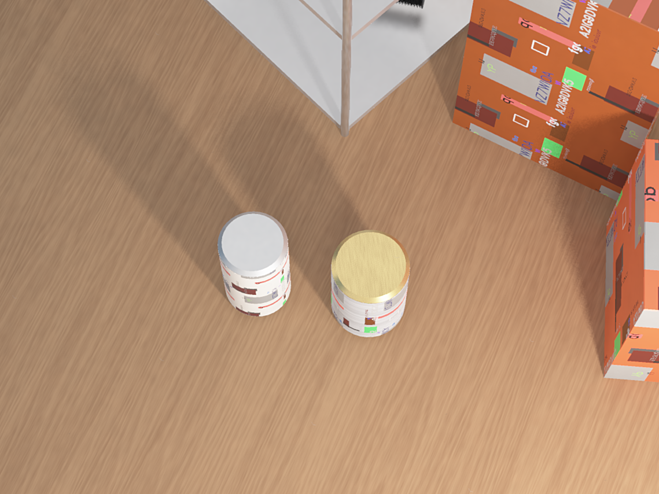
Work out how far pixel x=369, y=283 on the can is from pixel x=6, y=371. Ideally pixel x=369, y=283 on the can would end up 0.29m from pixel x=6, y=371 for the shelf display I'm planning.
Just about 0.38m.

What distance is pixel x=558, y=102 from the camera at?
1.45m or so.

